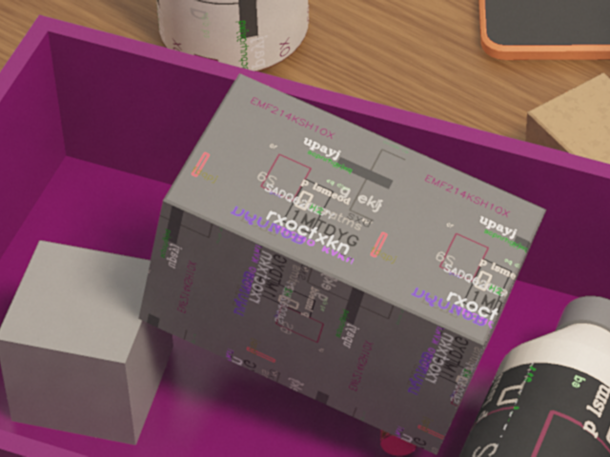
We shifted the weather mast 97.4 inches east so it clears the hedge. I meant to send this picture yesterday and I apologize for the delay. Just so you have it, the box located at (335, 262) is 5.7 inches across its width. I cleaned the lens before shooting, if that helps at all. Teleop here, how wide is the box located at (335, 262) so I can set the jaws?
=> 5.7 inches
